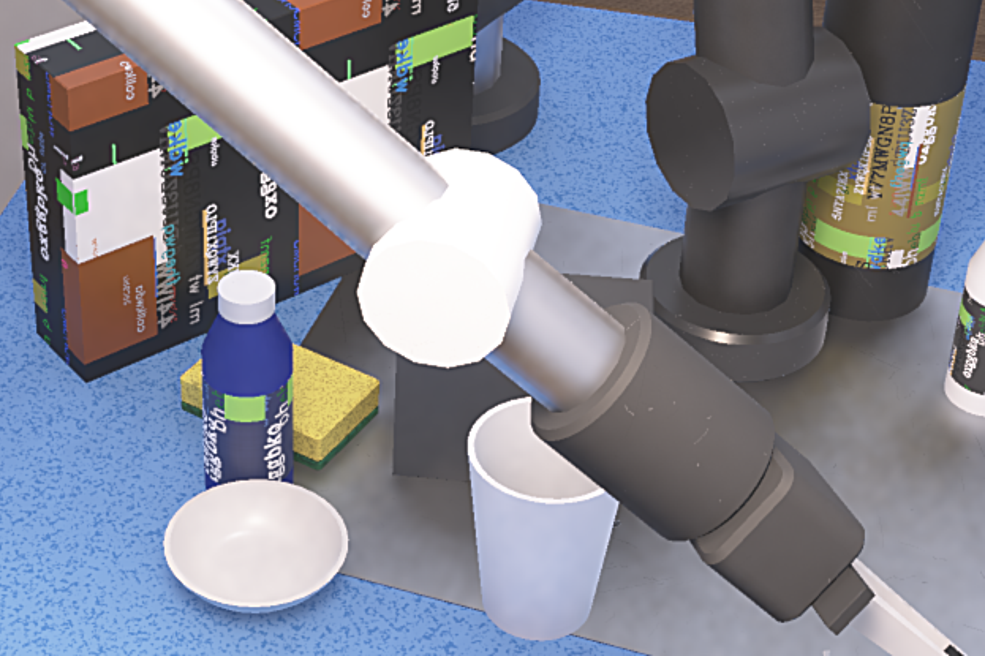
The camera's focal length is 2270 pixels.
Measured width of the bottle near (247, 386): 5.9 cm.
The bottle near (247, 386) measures 5.9 cm across.
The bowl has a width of 11.8 cm.
